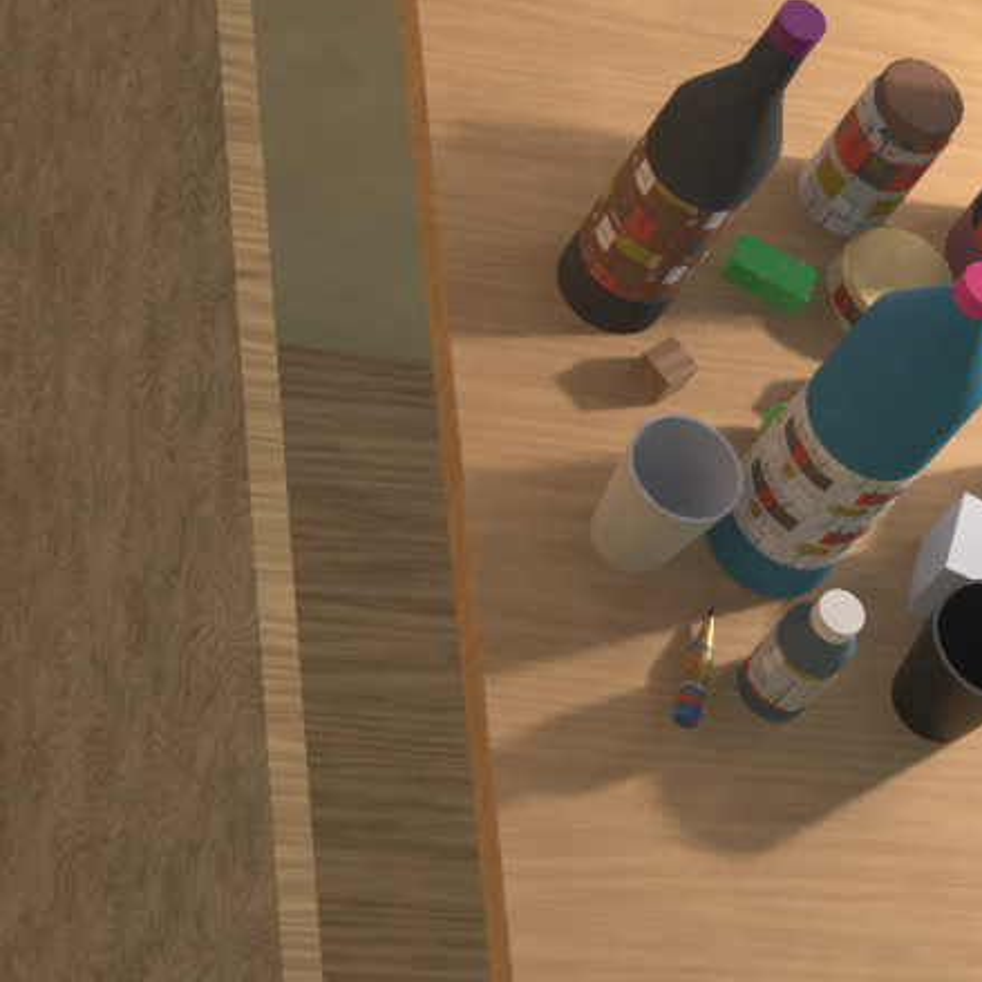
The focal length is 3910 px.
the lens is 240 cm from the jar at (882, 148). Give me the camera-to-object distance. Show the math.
Distance from the camera = 240.0 cm (as stated)
So the depth is 240.0 cm.
